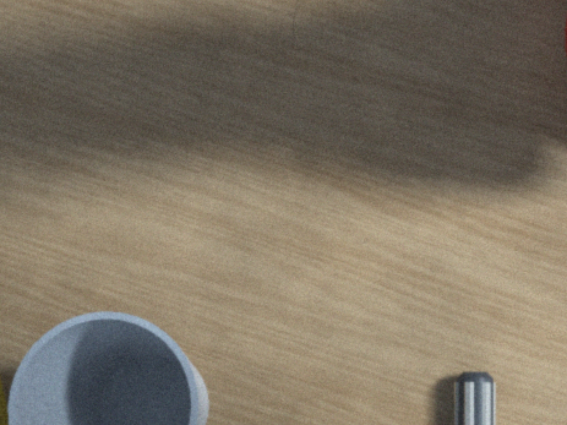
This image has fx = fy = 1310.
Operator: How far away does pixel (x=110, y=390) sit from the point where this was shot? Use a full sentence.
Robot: The z-distance from the camera to pixel (x=110, y=390) is 0.636m.
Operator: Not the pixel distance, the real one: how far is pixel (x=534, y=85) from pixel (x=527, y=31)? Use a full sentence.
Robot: The segment joining pixel (x=534, y=85) and pixel (x=527, y=31) has a length of 0.028m.
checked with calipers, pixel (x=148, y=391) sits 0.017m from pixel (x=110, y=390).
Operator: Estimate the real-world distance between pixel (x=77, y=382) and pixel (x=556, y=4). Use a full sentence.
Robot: As the crow flies, pixel (x=77, y=382) to pixel (x=556, y=4) is 0.276m.
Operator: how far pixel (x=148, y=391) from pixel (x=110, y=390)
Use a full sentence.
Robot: The distance from pixel (x=148, y=391) to pixel (x=110, y=390) is 0.017m.
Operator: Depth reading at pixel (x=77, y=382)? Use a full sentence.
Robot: Relative to the camera, pixel (x=77, y=382) sits at a depth of 0.569m.
